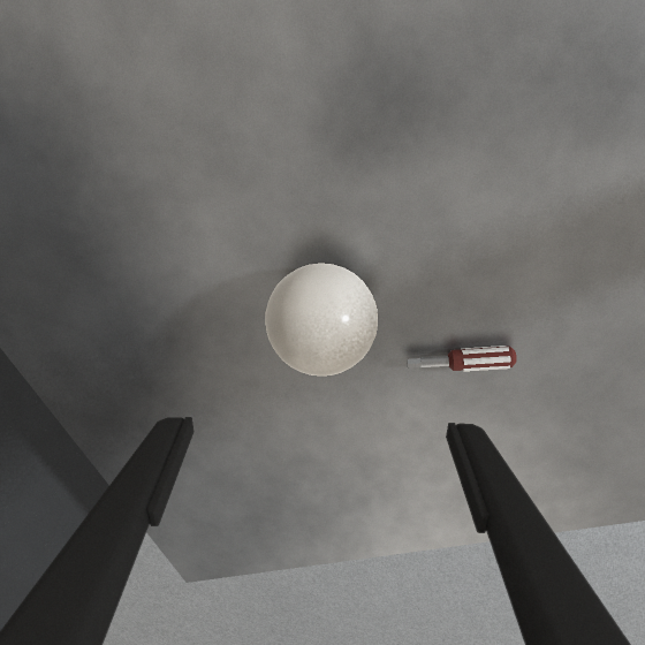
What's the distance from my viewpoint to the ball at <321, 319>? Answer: Approx. 10.9 in.
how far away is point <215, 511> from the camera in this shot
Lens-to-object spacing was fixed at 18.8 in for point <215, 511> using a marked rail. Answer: 18.8 in.
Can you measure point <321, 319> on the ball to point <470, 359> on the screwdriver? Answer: Approx. 5.1 in.
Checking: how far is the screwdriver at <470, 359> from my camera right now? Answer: Approx. 13.5 in.
